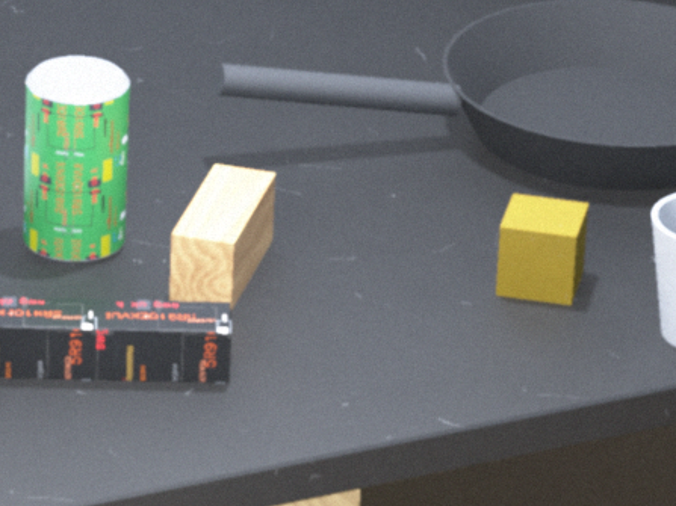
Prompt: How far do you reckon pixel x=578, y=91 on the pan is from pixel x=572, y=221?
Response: 0.3 m

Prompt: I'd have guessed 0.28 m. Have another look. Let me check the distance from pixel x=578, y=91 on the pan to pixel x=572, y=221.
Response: 0.3 m

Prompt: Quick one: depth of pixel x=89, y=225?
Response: 3.41 m

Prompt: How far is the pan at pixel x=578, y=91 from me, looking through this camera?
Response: 3.68 m

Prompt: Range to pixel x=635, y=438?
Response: 4.04 m

